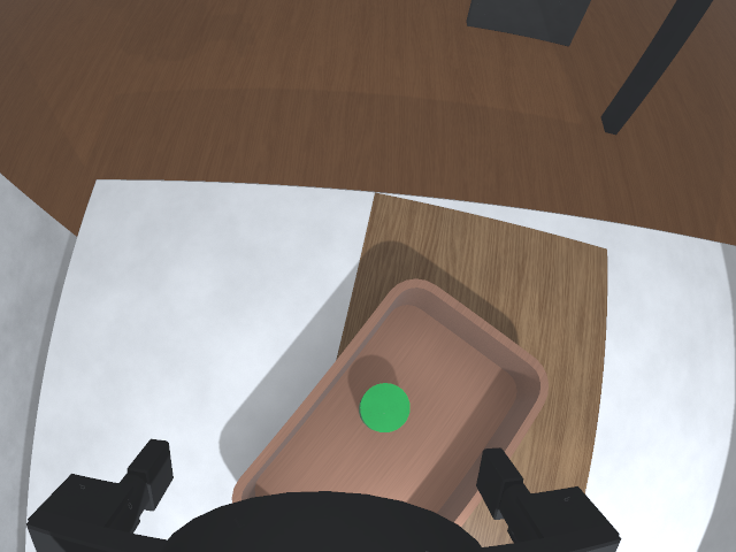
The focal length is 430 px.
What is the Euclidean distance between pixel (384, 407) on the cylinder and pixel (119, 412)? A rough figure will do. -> ~24 cm.
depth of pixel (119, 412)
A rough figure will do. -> ~33 cm.
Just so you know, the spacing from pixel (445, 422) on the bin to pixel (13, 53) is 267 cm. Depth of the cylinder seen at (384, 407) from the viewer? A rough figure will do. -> ~32 cm.
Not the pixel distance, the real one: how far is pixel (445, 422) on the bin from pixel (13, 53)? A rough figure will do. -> 267 cm.
